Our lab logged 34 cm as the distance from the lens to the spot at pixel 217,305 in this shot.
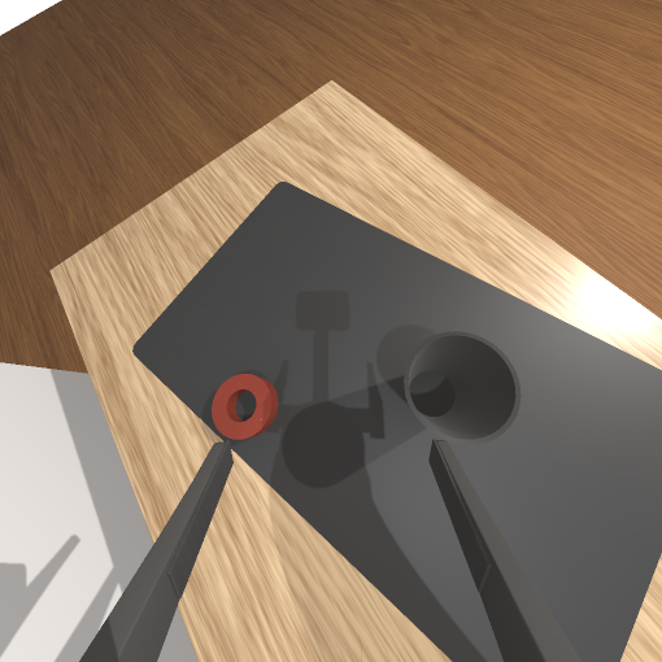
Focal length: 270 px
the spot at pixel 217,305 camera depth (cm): 34
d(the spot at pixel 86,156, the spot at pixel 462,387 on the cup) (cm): 248
